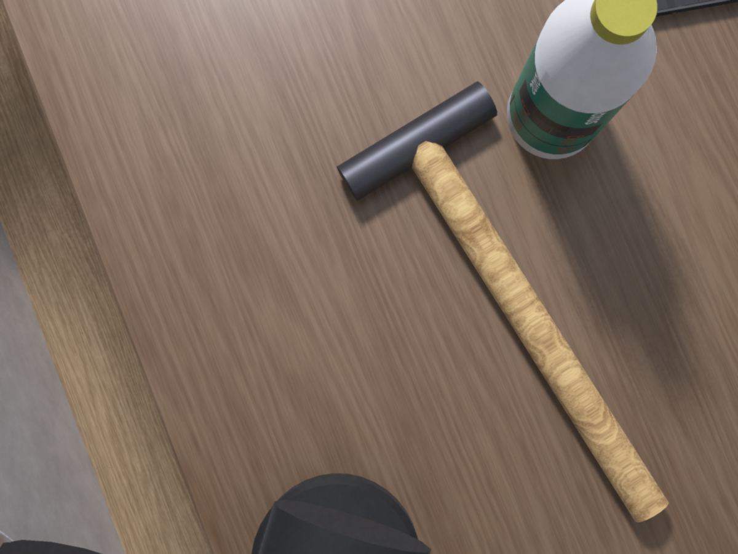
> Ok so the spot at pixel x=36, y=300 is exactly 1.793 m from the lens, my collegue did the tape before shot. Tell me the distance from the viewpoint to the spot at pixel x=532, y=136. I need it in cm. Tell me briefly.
The depth of the spot at pixel x=532, y=136 is 82.6 centimetres.
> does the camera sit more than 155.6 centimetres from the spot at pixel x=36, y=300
yes
